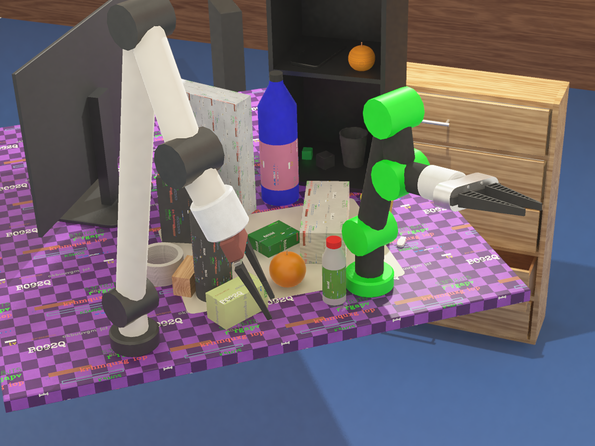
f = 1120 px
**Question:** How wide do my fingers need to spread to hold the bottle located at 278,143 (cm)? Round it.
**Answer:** Probably around 9 cm.

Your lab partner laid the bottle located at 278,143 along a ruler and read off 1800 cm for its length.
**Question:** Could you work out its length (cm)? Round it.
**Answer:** About 32 cm, going by the photo. Is 1800 cm a typo?

